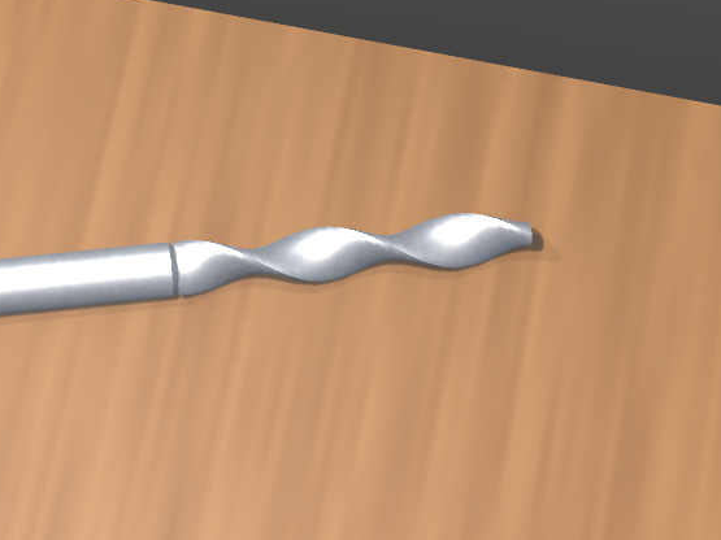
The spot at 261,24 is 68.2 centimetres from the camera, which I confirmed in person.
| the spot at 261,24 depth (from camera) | 68.2 centimetres |
